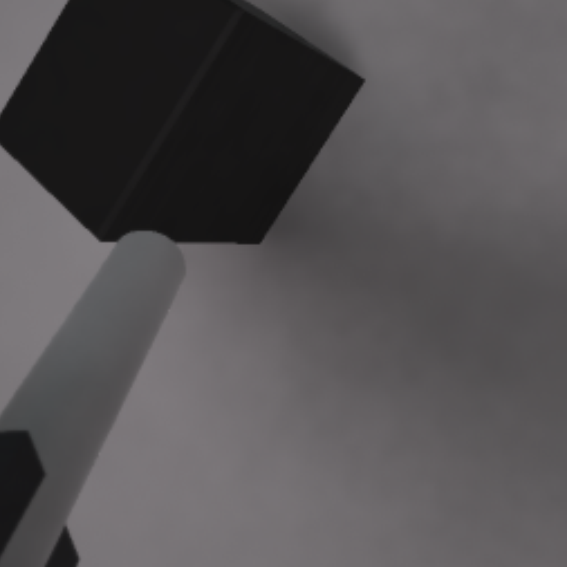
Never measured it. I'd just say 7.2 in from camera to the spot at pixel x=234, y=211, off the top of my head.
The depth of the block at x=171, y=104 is 4.9 in.
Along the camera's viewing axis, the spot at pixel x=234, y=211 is 6.3 in out.
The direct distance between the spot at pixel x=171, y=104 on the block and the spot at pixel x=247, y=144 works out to 1 in.
